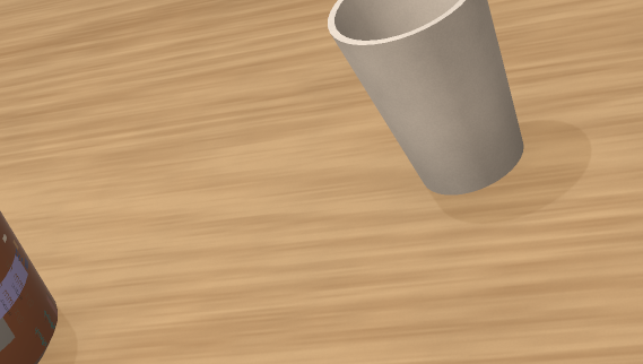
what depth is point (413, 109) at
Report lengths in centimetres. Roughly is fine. About 74 cm
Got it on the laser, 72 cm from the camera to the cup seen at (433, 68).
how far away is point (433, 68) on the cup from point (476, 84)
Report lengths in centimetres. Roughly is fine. About 2 cm
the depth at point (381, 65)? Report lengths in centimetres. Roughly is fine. About 72 cm
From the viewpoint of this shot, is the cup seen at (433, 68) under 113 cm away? Yes
